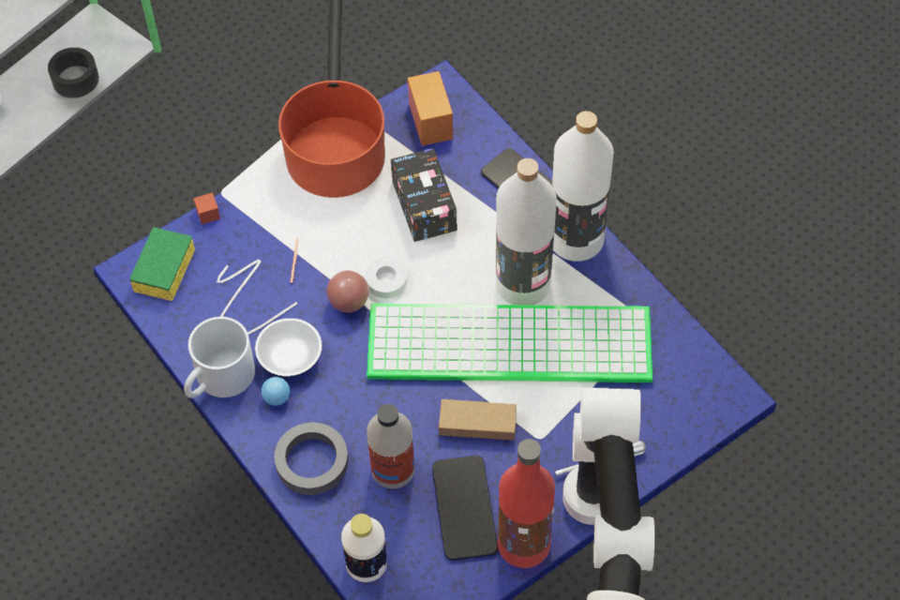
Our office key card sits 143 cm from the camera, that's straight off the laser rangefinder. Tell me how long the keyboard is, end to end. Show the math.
Depth ≈ 271.7 cm
Opposite edges: (369, 341), (651, 344)
Apparent span = √((651 - 369)² + (344 - 341)²) = 282 px
Focal length ≈ 1770 px
Actual span = depth × apparent span / focal length = 271.7 × 282 / 1770 = 43.3 cm
